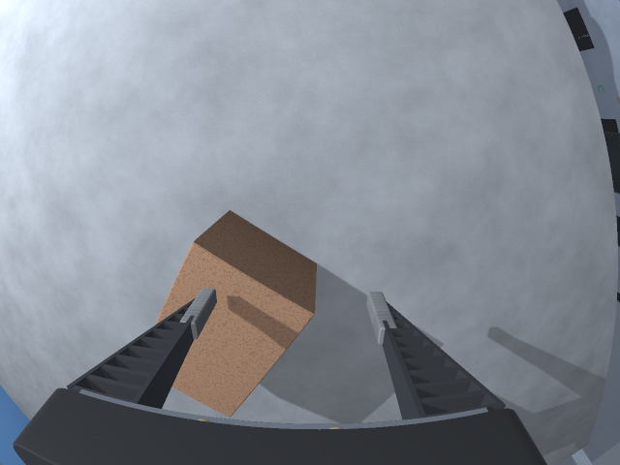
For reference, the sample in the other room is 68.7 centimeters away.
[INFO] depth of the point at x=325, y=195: 22.5 centimeters
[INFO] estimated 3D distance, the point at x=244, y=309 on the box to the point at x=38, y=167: 25.7 centimeters
